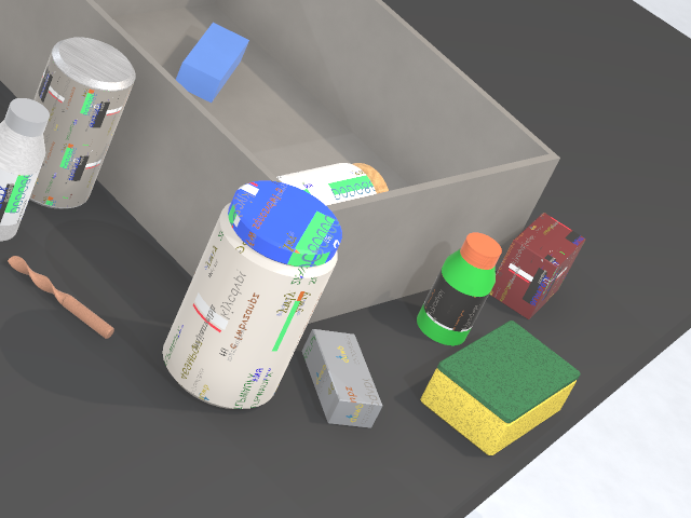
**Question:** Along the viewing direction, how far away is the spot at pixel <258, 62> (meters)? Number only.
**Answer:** 2.08

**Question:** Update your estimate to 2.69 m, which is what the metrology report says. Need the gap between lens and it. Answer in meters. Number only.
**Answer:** 2.69

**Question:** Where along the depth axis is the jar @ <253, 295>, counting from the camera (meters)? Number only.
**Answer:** 2.08

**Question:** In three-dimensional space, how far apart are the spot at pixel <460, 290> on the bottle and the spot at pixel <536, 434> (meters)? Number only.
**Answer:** 0.16

